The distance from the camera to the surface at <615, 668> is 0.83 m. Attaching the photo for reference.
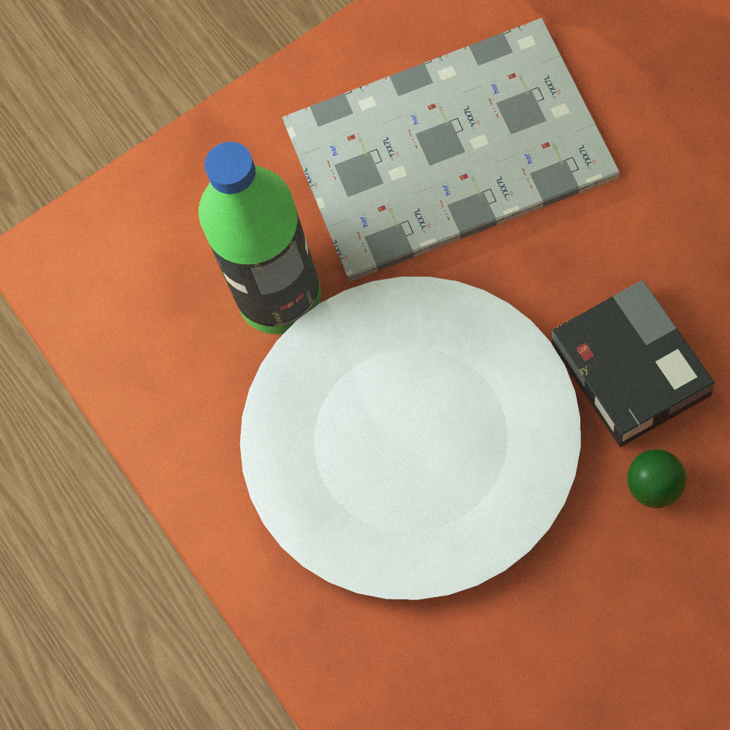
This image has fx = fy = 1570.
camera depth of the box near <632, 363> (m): 0.868
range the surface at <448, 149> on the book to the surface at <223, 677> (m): 0.746
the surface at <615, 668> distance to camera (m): 0.83
